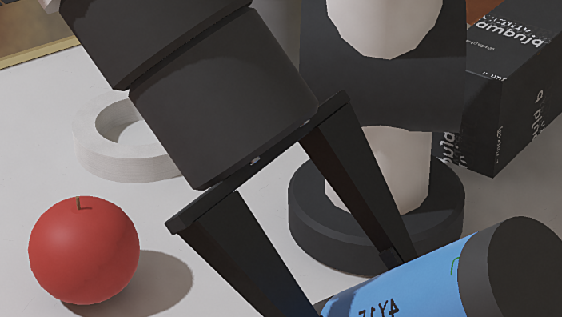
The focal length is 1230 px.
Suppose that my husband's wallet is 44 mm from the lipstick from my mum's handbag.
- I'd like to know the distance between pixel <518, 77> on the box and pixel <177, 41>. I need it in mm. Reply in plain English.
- It's about 554 mm.
